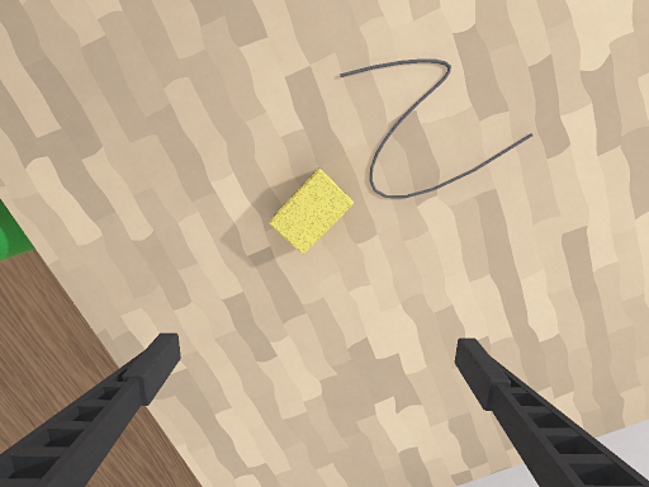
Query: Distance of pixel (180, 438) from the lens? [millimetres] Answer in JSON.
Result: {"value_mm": 510}
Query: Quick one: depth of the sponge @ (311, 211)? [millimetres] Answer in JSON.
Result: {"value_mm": 383}
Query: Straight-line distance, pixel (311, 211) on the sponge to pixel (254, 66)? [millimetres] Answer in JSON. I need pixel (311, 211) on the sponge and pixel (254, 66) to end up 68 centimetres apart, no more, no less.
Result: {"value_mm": 180}
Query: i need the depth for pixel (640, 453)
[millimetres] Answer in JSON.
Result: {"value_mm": 494}
